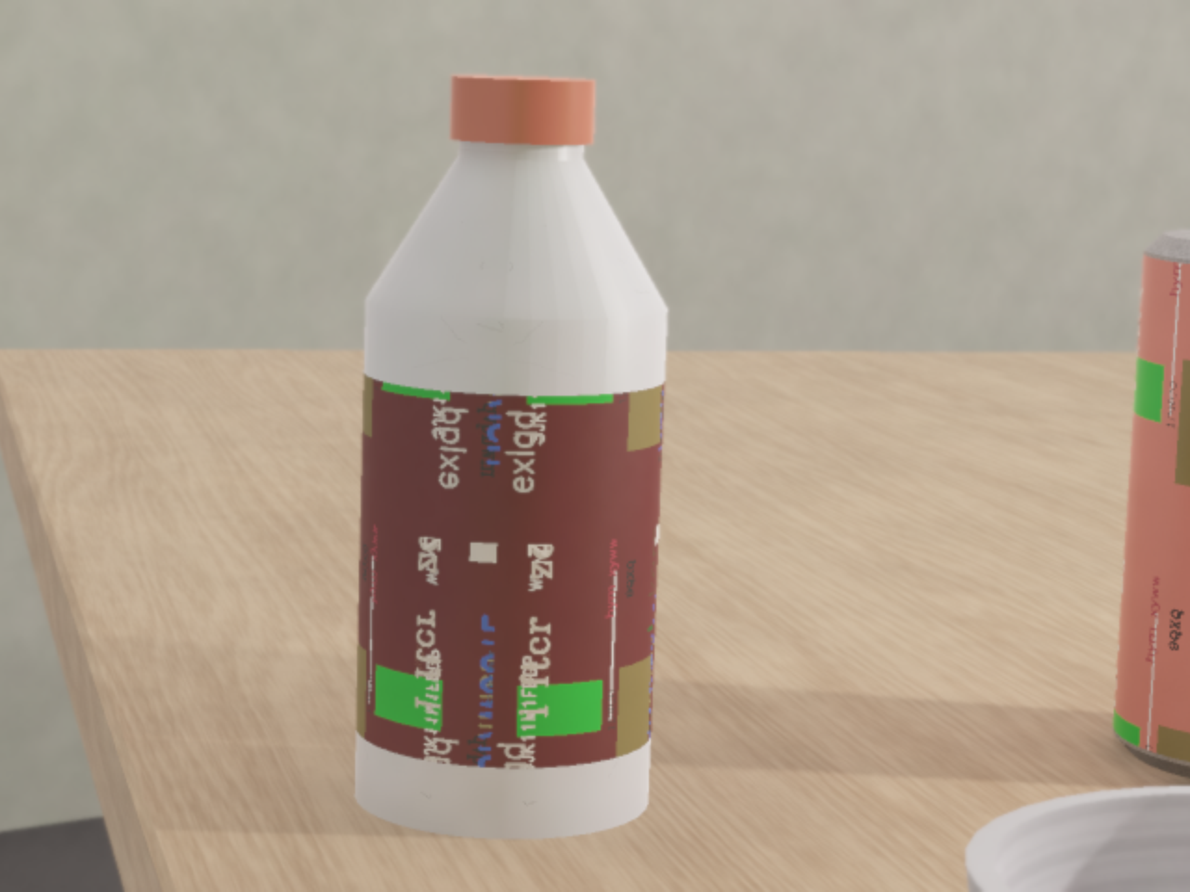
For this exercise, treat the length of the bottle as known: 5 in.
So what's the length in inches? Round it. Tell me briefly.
It's 5 in.
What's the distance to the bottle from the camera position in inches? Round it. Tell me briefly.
The depth is 18 in.
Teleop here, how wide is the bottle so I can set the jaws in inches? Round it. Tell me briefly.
2 in
